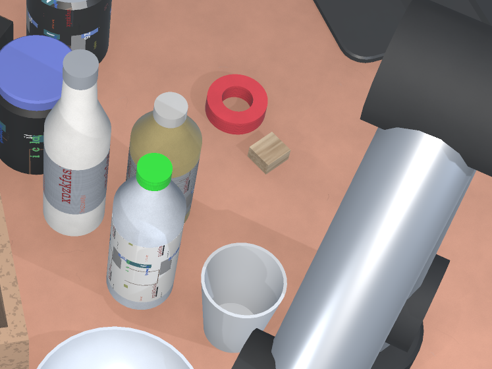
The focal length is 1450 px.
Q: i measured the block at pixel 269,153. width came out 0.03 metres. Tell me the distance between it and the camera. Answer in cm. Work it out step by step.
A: Actual size = 3.0 cm (as stated)
Edges: (254, 162), (282, 143)
Apparent size = √((282 - 254)² + (162 - 143)²) = 34 px
Distance = focal length · actual size / apparent size = 1450 · 3.0 / 34 = 127.9 cm
